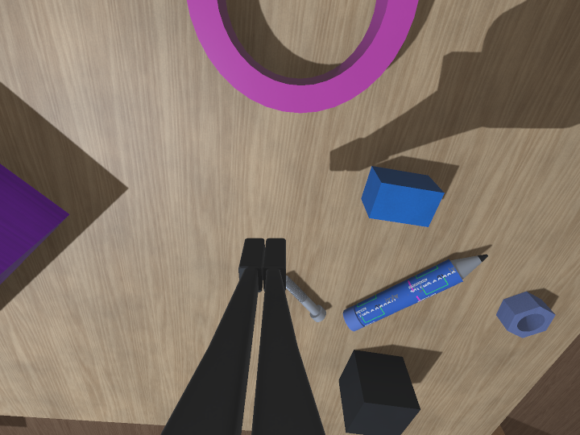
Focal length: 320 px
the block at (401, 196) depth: 0.19 m.
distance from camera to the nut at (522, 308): 0.255 m.
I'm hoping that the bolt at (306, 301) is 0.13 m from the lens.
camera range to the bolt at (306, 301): 0.257 m.
